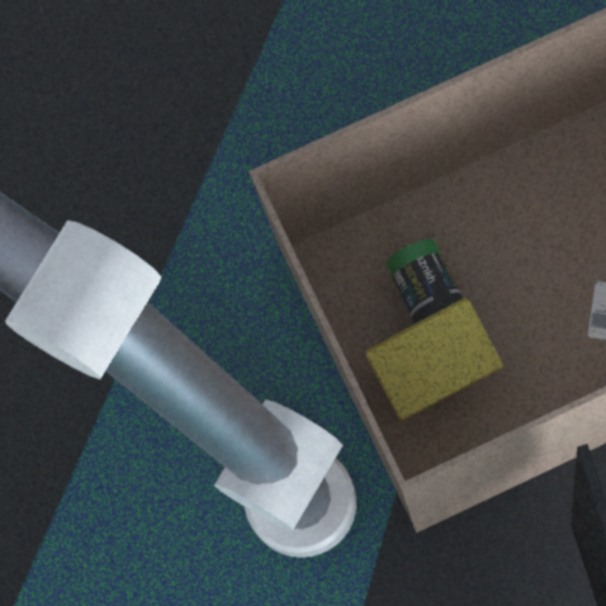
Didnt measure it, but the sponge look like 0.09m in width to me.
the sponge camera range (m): 1.97
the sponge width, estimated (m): 0.07
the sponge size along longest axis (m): 0.1
